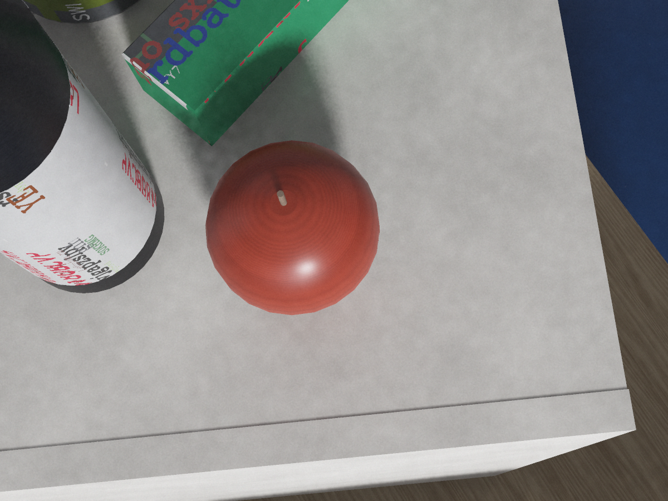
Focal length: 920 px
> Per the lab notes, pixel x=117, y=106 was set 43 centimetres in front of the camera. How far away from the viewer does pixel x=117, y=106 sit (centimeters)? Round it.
43
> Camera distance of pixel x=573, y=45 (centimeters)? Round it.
188
